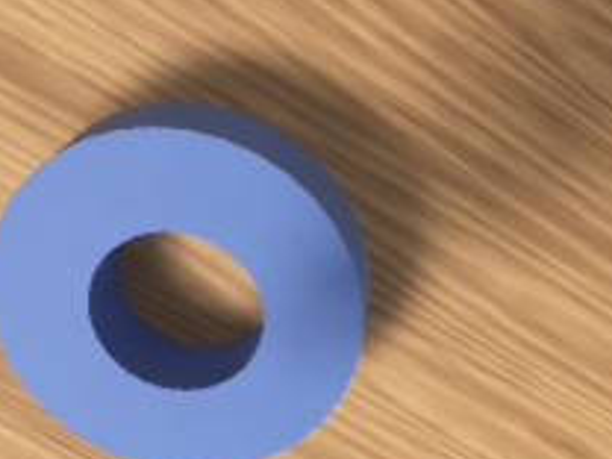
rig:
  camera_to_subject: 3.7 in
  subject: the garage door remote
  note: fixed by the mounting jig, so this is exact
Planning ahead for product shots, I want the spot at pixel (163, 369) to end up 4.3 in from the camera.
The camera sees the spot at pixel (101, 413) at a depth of 7.6 in.
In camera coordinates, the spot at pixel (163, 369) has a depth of 7.7 in.
